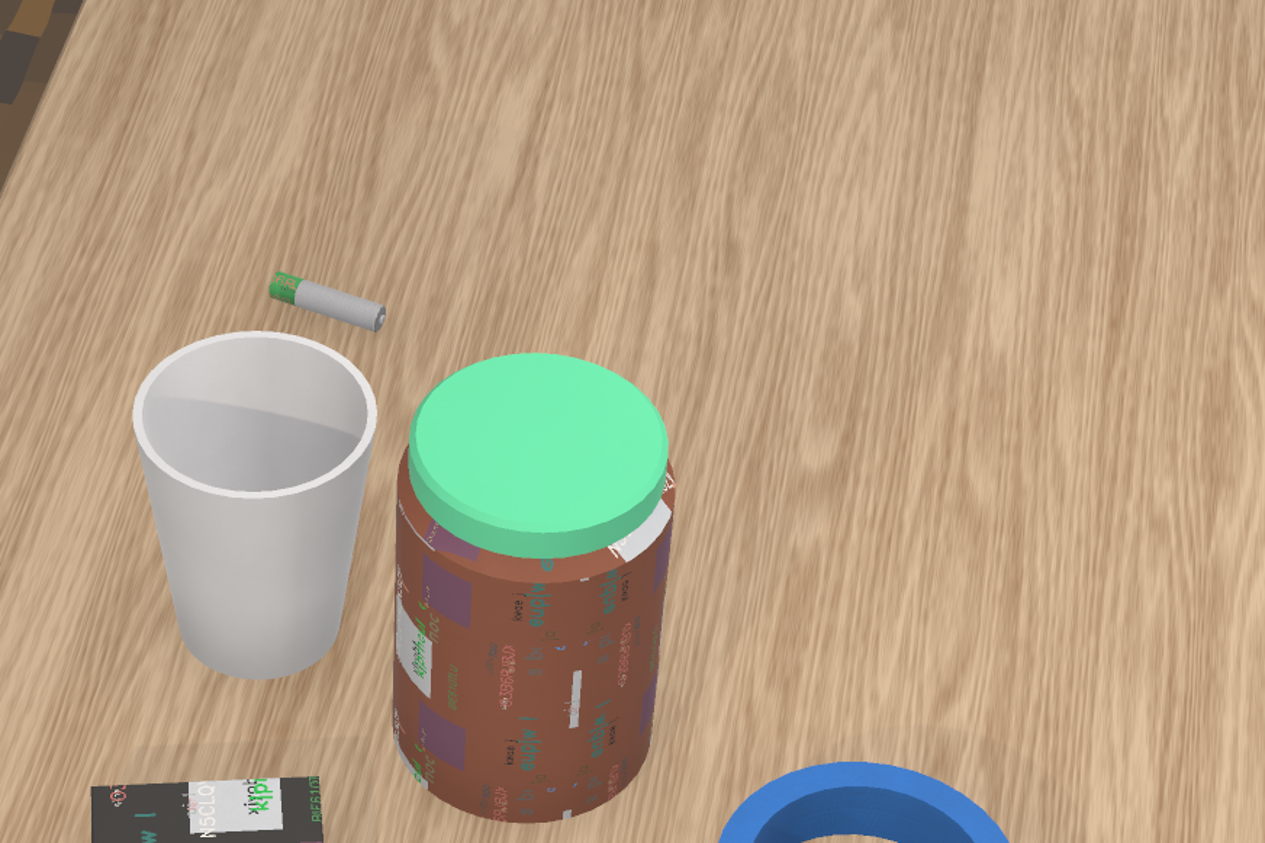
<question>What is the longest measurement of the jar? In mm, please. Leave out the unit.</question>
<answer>153</answer>
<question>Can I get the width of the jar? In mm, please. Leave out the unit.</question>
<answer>84</answer>
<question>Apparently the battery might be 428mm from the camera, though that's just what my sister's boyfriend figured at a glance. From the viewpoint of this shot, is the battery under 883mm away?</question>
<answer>No.</answer>
